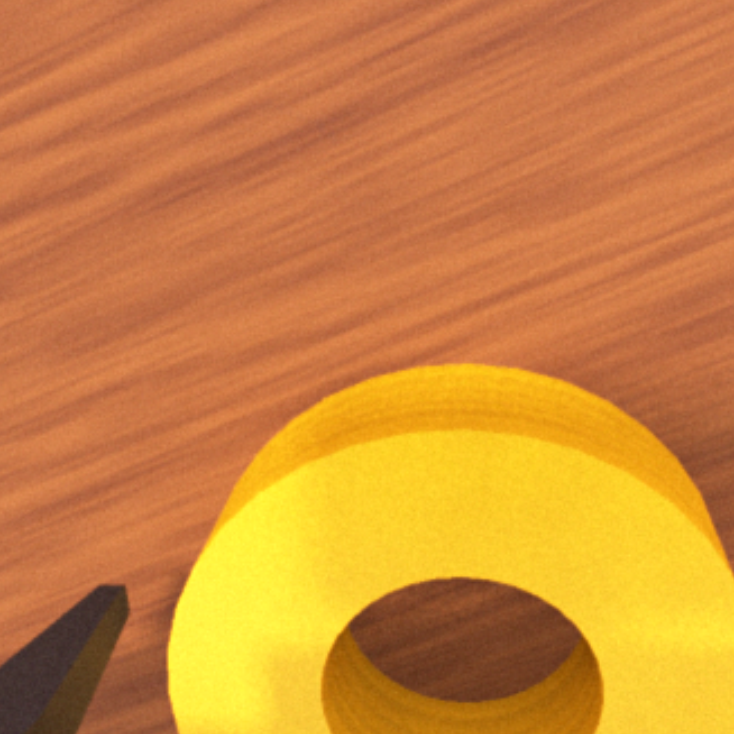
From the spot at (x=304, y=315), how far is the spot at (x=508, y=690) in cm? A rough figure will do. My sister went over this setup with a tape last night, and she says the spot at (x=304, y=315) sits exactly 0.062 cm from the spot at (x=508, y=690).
I think there's been a mix-up: it looks like 6 cm, not 0.062 cm.

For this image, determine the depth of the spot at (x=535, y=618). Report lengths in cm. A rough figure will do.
13 cm from the camera.

